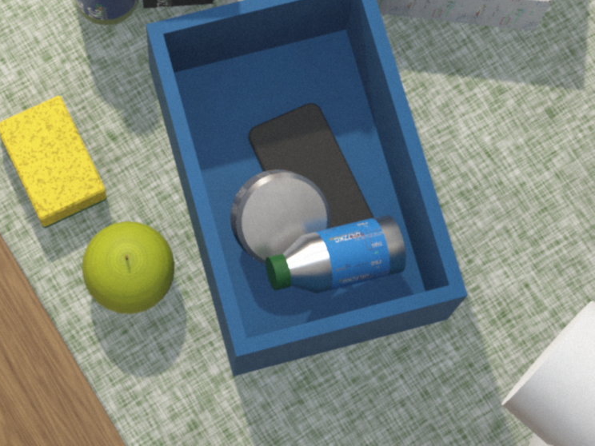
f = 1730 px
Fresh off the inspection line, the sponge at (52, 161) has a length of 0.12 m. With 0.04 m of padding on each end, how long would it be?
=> 0.2 m
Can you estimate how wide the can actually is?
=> 0.1 m
